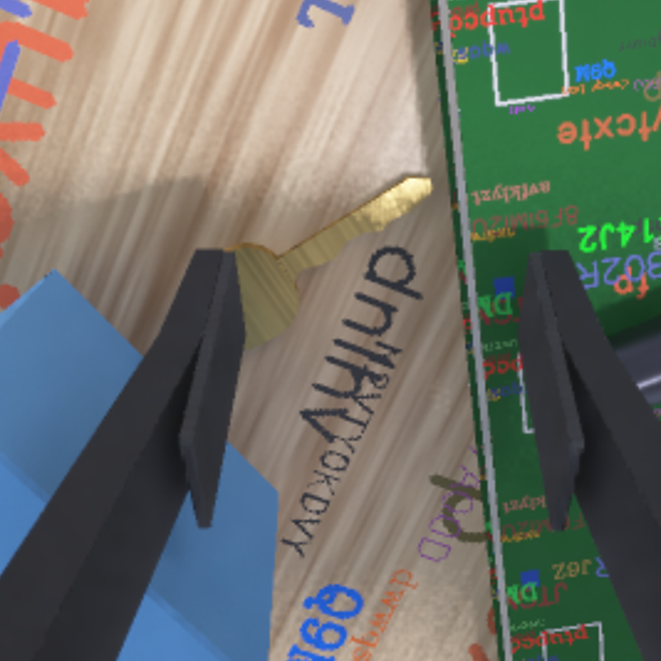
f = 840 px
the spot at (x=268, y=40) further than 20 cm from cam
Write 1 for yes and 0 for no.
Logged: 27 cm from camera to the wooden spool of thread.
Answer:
0
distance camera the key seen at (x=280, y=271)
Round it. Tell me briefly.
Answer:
Approximately 17 cm.
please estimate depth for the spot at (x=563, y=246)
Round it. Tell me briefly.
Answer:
Somewhere near 15 cm.
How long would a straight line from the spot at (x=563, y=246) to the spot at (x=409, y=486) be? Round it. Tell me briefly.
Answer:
approx 7 cm
